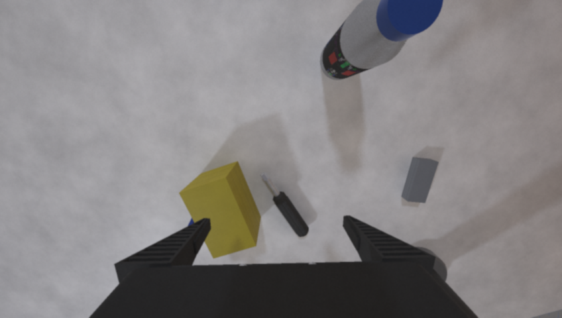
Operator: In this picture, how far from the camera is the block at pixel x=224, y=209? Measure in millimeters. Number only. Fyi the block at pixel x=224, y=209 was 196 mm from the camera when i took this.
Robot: 196
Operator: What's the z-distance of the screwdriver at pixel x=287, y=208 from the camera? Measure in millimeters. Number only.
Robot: 238
